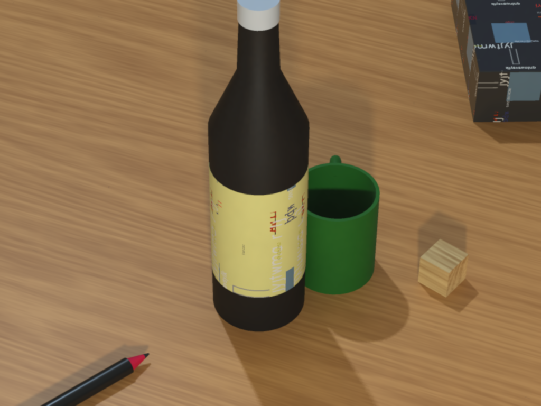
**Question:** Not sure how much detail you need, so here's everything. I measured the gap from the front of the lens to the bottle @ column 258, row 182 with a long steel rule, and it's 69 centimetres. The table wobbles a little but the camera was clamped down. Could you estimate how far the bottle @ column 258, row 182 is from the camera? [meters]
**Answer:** 0.69 m

